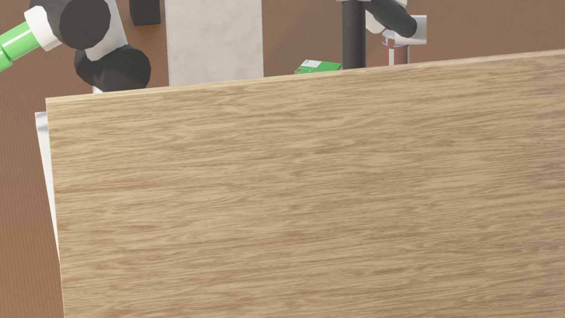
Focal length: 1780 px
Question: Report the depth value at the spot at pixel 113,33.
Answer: About 3.32 meters.

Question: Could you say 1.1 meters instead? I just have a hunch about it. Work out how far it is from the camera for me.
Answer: About 3.32 meters.

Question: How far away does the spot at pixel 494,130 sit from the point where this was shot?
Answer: About 2.73 meters.

